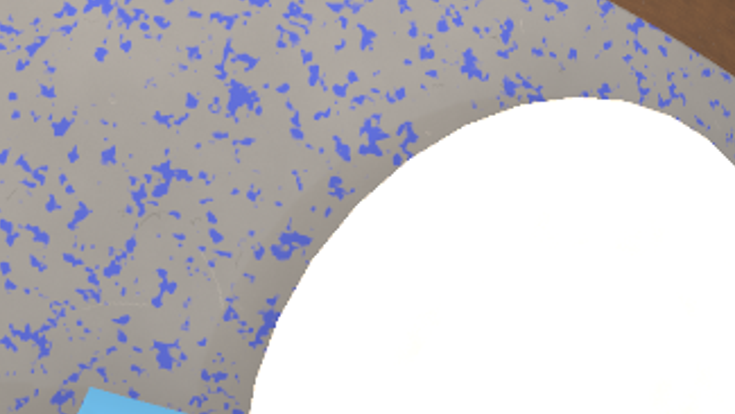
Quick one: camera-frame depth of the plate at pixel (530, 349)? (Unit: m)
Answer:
0.244 m
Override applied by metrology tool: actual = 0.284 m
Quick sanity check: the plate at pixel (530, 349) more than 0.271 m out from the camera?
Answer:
yep
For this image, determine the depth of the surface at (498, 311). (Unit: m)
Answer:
0.278 m
